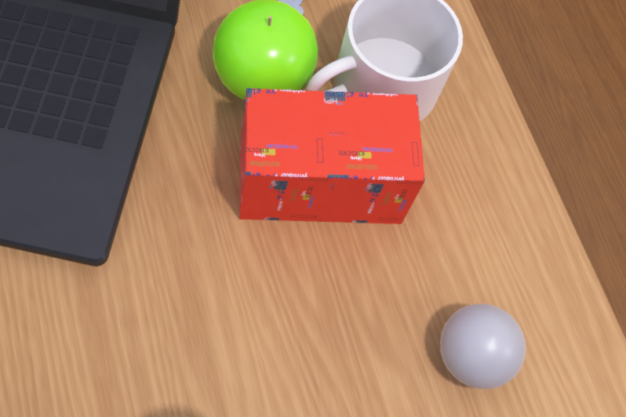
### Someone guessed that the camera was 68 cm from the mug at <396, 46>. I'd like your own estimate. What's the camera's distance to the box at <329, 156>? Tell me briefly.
The box at <329, 156> sits about 65 cm away.

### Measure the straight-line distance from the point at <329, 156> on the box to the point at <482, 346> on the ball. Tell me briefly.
15.9 cm or so.

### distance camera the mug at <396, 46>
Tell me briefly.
About 78.8 cm from the camera.

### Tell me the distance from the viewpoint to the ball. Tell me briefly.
Close to 62 cm.

